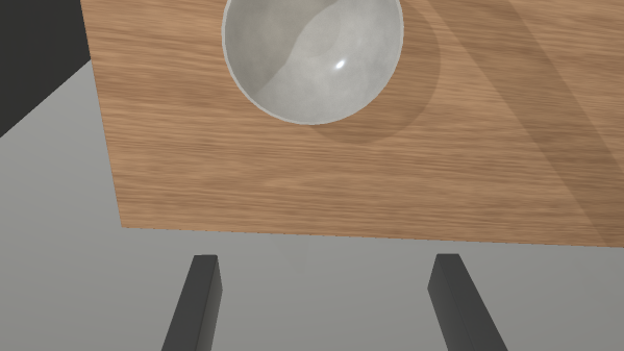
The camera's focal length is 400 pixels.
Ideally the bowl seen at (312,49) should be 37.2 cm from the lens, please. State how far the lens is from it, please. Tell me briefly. Roughly 43.9 cm.
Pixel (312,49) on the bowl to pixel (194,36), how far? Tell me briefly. Roughly 12.6 cm.
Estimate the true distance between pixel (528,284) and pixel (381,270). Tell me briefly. Estimated: 84.9 cm.
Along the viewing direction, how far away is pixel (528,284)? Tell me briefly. Roughly 218.4 cm.
